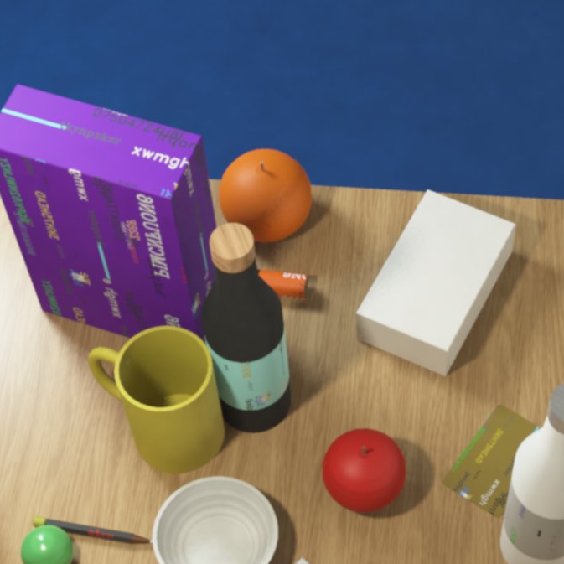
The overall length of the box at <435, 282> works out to 14.3cm.
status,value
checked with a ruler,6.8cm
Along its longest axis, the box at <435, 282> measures 6.8cm.
